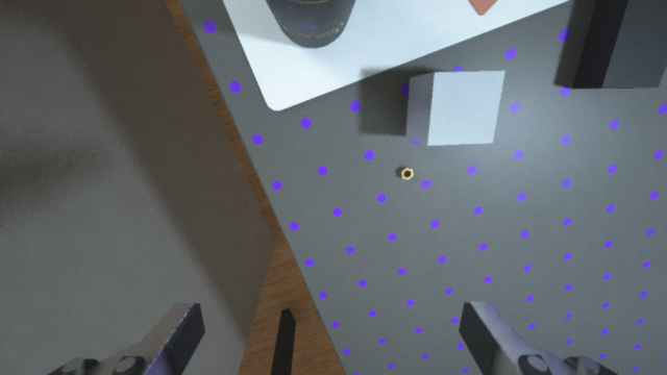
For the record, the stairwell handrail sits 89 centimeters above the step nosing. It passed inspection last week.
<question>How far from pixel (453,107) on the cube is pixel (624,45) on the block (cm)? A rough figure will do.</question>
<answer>13 centimeters.</answer>
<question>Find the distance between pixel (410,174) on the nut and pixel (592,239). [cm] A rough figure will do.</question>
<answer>21 centimeters.</answer>
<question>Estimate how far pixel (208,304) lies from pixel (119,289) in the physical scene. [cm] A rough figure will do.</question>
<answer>25 centimeters.</answer>
